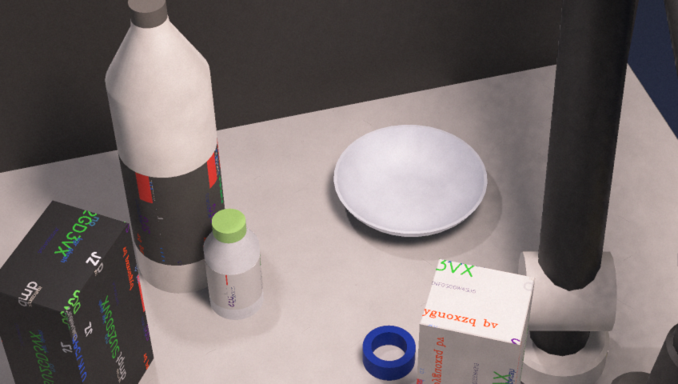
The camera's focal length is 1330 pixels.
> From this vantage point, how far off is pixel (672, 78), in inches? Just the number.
94.5
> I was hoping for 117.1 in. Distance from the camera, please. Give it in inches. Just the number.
94.5
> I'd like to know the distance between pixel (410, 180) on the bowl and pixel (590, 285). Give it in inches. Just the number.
11.7
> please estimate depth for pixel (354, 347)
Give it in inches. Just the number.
47.7
